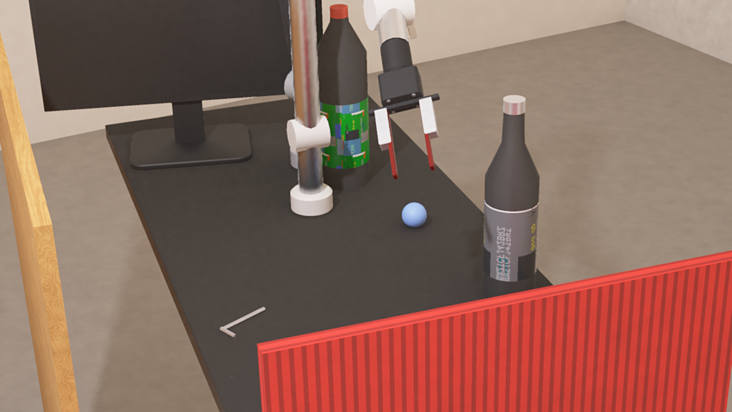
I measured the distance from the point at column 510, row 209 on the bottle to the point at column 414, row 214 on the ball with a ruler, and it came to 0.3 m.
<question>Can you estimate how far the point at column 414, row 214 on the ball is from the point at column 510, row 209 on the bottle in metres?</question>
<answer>The straight-line distance between the point at column 510, row 209 on the bottle and the point at column 414, row 214 on the ball is 0.3 m.</answer>
